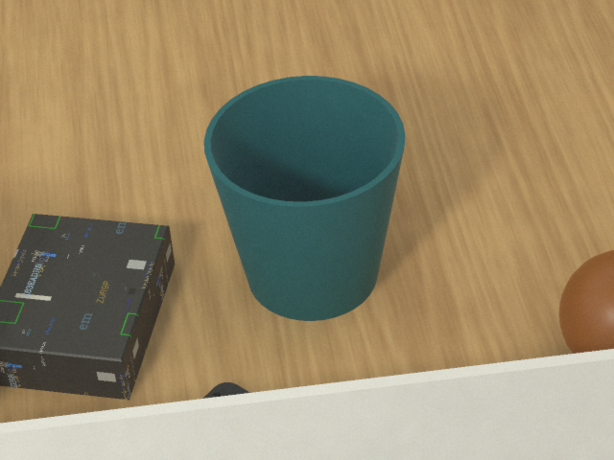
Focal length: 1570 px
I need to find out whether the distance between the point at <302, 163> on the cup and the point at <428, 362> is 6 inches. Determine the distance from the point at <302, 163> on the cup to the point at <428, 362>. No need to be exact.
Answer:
4 inches
